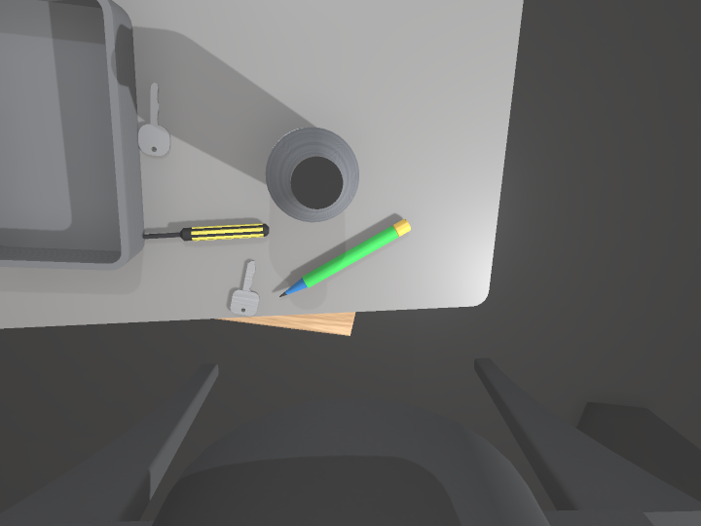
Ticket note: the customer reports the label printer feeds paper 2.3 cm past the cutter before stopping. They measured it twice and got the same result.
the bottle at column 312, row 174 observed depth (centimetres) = 23.9
